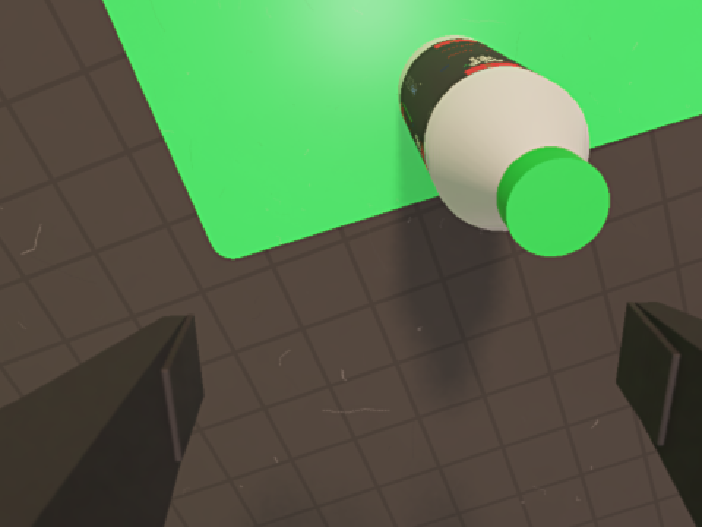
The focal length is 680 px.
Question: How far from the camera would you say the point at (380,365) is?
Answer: The point at (380,365) has a depth from the camera of 0.435 m.

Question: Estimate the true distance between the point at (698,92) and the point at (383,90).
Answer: A string stretched from the point at (698,92) to the point at (383,90) would measure 0.173 m.

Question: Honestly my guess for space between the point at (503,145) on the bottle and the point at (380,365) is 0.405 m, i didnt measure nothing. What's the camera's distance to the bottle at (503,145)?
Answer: Seen from the camera, the bottle at (503,145) lies at a depth of 0.213 m.

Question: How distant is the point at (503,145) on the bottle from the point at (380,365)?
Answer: The vector from the point at (503,145) on the bottle to the point at (380,365) has a length of 0.246 m.

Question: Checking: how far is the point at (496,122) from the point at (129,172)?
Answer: Straight-line distance, the point at (496,122) to the point at (129,172): 0.232 m.

